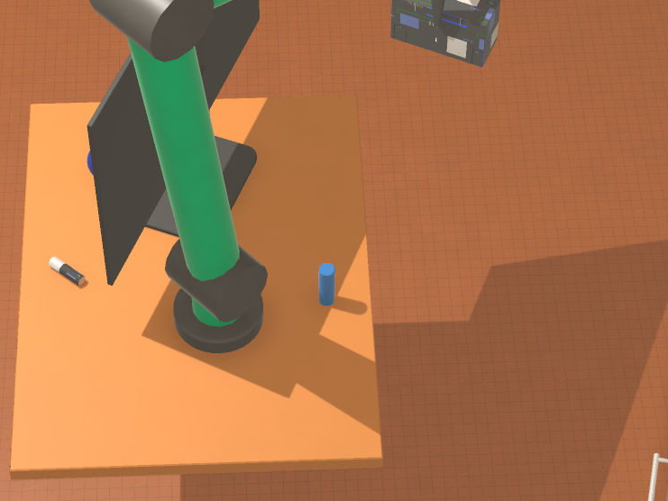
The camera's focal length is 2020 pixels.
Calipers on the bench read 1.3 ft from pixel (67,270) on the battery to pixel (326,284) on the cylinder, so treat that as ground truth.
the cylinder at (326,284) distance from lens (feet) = 9.8
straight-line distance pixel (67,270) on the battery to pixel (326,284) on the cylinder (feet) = 1.3
